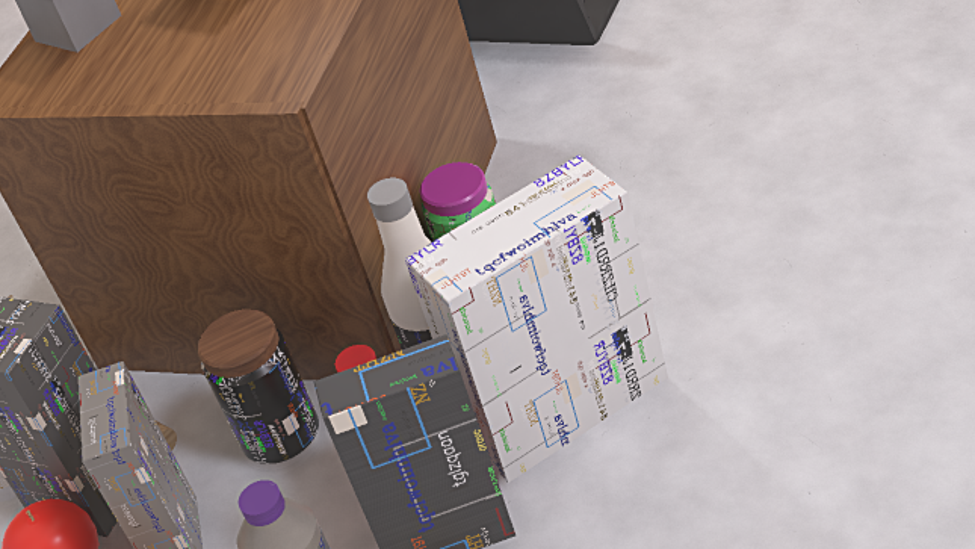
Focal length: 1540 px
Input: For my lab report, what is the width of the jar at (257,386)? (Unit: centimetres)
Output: 6.6 cm
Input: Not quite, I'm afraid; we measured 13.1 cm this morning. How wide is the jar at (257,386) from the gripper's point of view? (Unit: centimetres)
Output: 13.1 cm
